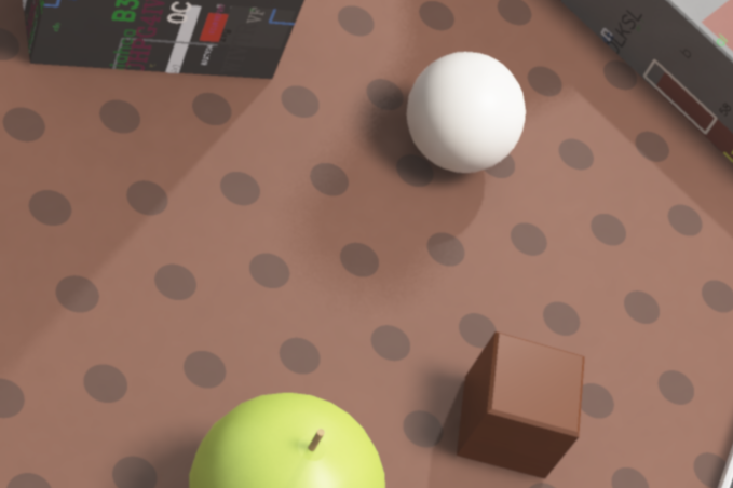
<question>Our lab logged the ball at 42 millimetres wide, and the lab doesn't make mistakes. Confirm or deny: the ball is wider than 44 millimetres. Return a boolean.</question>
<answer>False</answer>
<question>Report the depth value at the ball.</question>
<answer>Approximately 699 millimetres.</answer>
